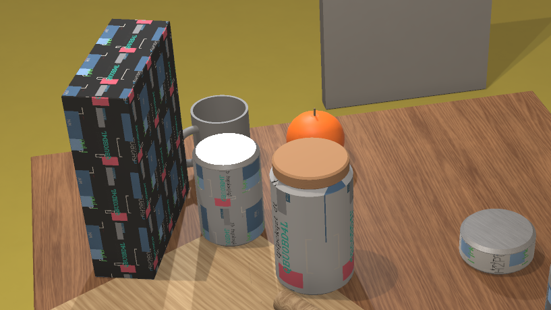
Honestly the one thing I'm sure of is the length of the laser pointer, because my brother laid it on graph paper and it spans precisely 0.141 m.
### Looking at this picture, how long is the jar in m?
0.166

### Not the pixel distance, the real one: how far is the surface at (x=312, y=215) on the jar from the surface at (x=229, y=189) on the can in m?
0.133

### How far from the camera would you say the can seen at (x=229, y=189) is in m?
1.161

